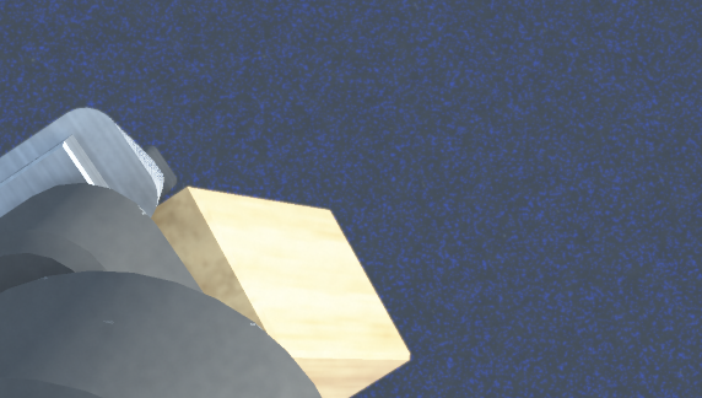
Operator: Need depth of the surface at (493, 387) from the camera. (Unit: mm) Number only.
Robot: 1936
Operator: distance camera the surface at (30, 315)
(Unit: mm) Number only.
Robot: 383
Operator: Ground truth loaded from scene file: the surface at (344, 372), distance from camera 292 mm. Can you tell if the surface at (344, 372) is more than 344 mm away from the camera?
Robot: Nope
